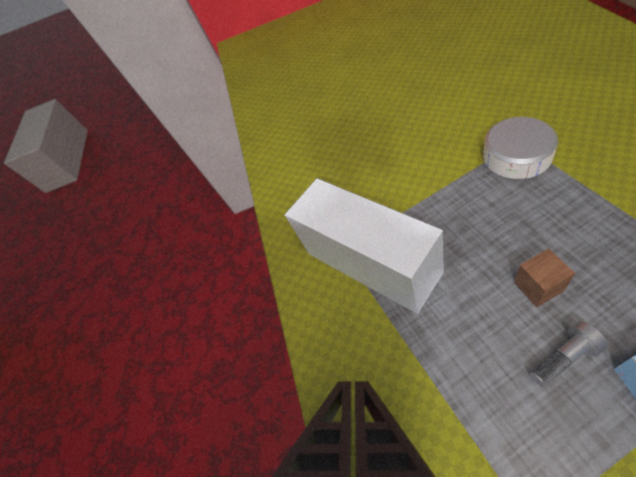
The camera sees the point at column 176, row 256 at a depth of 141cm.
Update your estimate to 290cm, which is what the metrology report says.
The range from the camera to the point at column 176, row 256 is 290cm.
